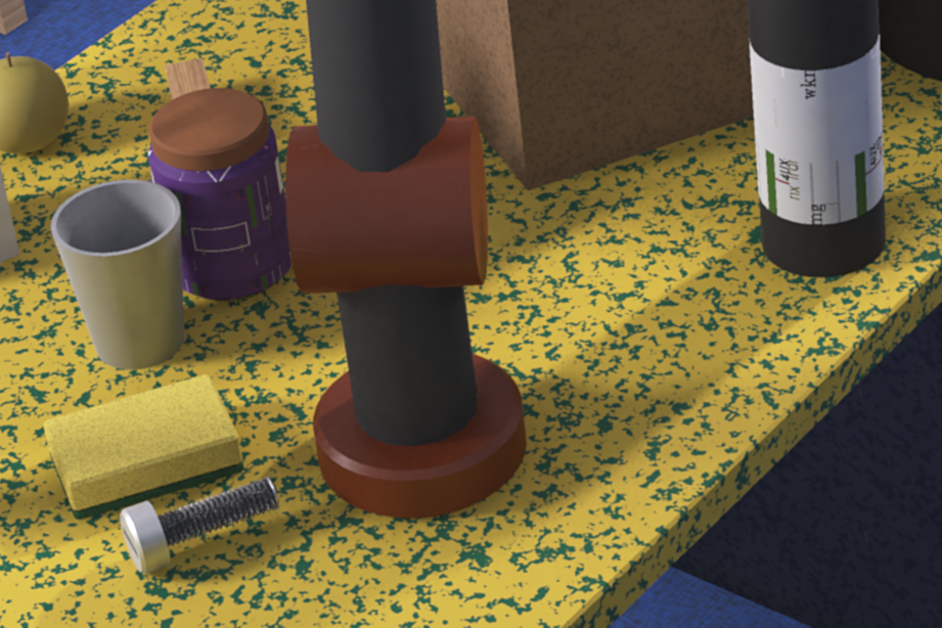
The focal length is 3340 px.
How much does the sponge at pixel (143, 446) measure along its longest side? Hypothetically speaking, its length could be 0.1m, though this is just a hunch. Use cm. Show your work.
Depth ≈ 191.0 cm
Endpoints: (57, 471), (230, 420)
Size in the image = √((230 − 57)² + (471 − 420)²) = 180 px
Real size = depth × size in the image / focal length = 191.0 × 180 / 3340 = 10.3 cm
